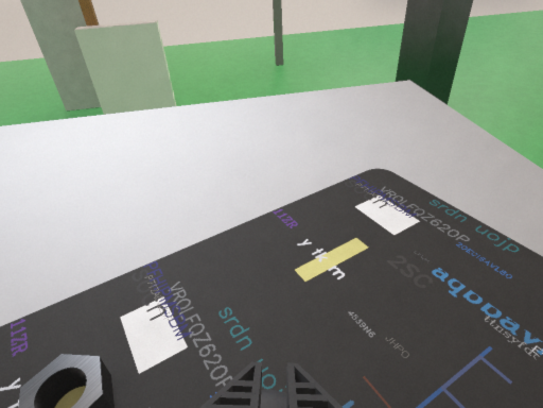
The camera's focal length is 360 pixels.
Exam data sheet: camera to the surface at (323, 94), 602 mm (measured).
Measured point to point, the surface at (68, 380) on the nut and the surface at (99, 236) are 150 mm apart.
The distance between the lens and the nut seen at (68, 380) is 217 mm.
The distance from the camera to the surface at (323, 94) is 602 mm.
